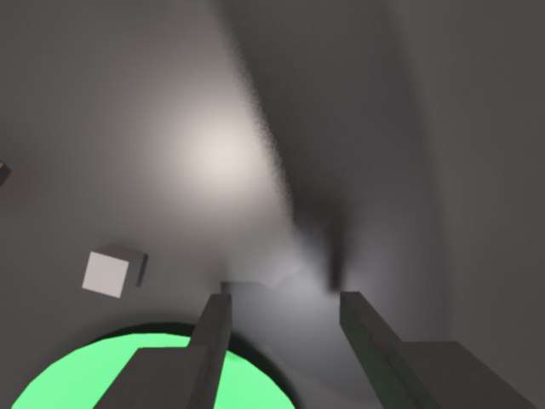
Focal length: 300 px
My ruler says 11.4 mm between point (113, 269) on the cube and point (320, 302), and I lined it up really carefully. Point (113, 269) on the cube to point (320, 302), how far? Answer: About 11.4 cm, going by the photo. Is 11.4 mm a typo?
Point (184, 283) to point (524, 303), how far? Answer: ~20.1 cm.
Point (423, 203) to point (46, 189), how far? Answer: ~21.3 cm.
